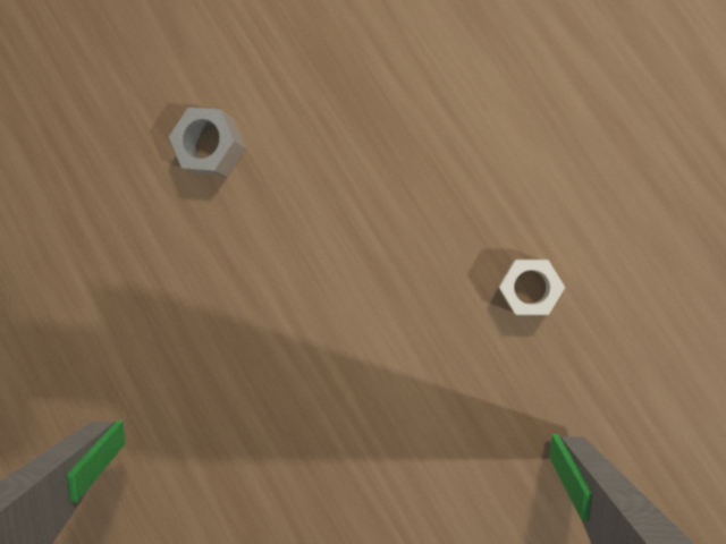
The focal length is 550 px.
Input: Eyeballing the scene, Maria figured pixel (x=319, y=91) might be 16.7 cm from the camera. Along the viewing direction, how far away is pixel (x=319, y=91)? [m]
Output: 0.147
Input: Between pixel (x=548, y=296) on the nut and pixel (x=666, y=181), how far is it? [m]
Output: 0.04
